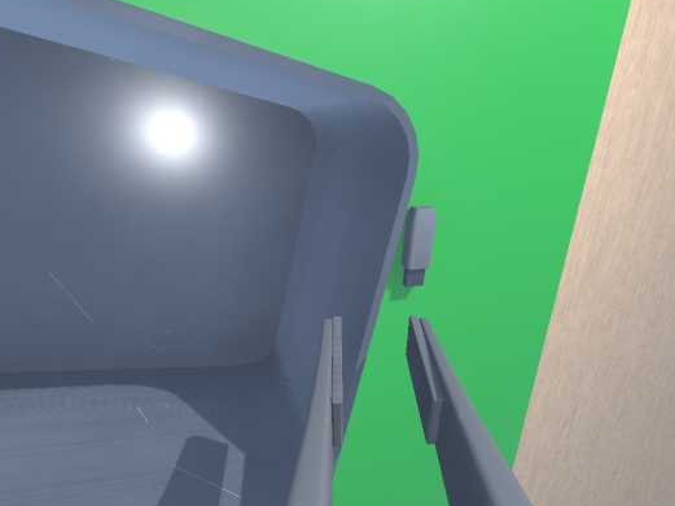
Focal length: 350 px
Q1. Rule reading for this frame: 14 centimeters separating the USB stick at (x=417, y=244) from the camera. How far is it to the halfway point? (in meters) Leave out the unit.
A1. 0.07

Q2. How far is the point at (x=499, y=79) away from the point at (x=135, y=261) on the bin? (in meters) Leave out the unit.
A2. 0.148

